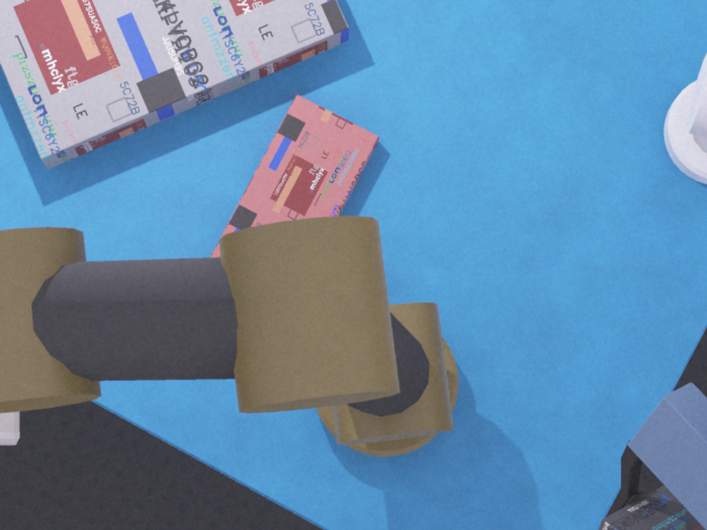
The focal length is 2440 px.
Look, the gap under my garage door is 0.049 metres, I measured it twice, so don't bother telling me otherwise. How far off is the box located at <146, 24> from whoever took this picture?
2.24 metres.

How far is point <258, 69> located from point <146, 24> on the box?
0.11 metres.

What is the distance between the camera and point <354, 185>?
2.26 metres.

